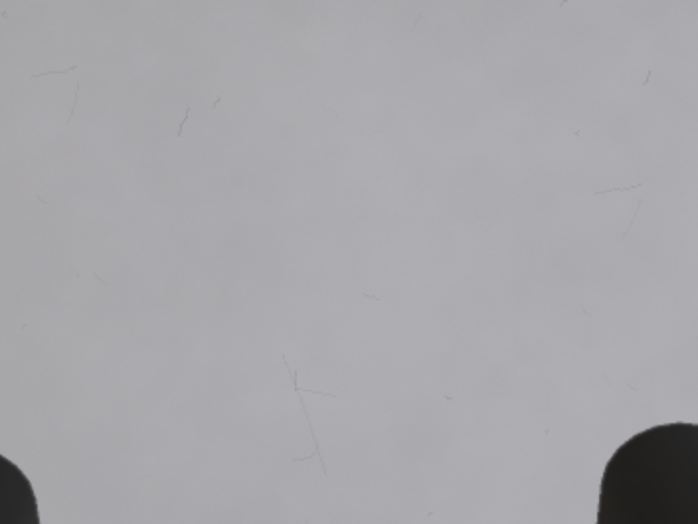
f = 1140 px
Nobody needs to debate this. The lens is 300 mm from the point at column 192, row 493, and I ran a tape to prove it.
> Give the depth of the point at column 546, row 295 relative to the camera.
Approximately 278 mm.
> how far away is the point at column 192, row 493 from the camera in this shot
300 mm.
